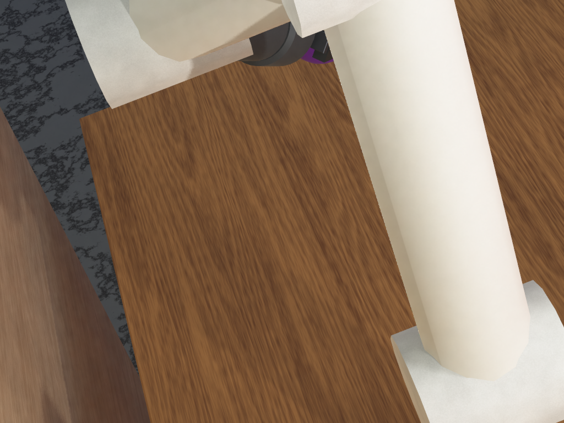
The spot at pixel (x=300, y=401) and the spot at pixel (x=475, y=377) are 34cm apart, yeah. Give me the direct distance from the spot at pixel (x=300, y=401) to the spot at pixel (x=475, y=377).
34cm
